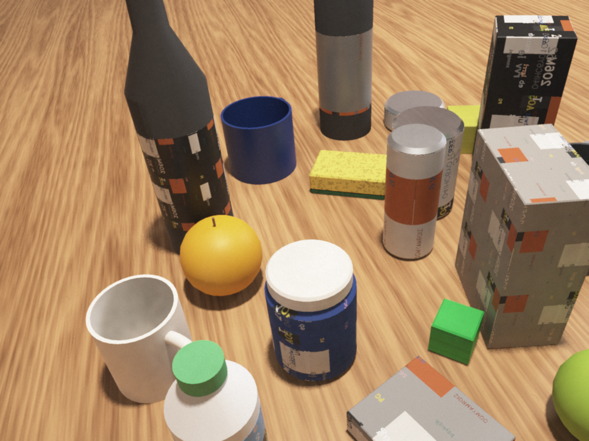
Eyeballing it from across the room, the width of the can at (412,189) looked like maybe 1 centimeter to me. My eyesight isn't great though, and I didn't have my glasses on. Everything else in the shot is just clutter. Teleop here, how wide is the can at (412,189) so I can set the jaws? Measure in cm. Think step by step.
Depth ≈ 48.1 cm
Opposite edges: (385, 190), (439, 192)
Size in the image = √((439 − 385)² + (192 − 190)²) = 54 px
Focal length ≈ 500 px
True size = depth × size in the image / focal length = 48.1 × 54 / 500 = 5.2 cm
